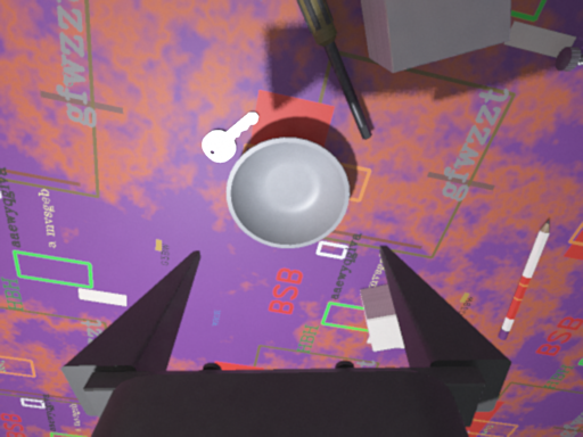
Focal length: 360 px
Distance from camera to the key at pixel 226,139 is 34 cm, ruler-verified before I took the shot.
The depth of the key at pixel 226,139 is 34 cm.
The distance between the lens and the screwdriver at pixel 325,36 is 28.4 cm.
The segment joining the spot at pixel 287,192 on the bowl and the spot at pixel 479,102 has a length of 19.4 cm.
